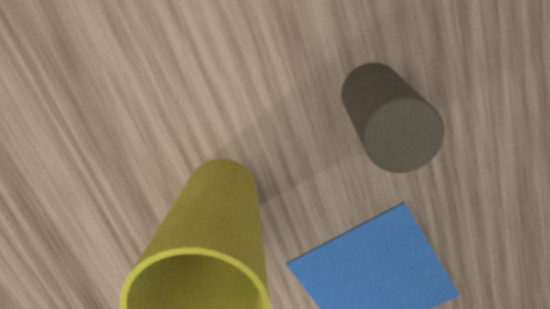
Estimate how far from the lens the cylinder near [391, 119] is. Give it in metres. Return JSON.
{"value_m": 0.2}

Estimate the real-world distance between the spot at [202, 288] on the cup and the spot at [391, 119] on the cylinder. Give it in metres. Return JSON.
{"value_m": 0.141}

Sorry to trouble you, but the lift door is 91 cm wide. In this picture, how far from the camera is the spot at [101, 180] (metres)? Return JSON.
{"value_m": 0.3}

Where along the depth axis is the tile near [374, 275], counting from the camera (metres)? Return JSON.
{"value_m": 0.33}

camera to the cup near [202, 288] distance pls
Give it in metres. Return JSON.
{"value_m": 0.25}

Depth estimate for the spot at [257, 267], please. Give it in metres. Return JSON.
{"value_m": 0.197}

